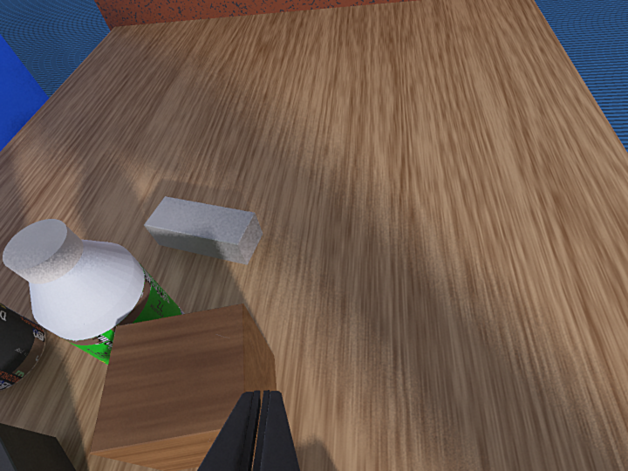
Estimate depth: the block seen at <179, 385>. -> 7 inches.
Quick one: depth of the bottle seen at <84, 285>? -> 7 inches.
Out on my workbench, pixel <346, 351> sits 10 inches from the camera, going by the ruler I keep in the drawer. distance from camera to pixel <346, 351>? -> 10 inches.
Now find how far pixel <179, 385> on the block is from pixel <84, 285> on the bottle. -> 3 inches.
